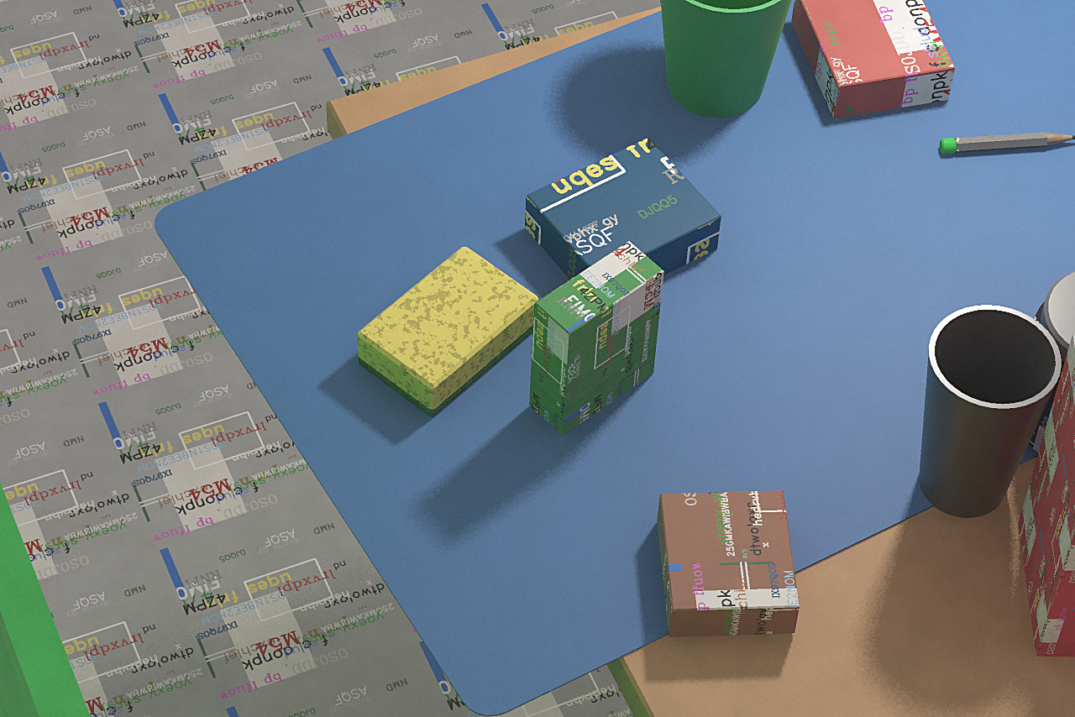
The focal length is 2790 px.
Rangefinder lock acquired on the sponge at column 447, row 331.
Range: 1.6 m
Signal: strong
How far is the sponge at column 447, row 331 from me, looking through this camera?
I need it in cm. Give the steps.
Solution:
Distance from the camera ~ 160.0 cm (from the question)
No estimate is needed, so the answer is 160.0 cm.
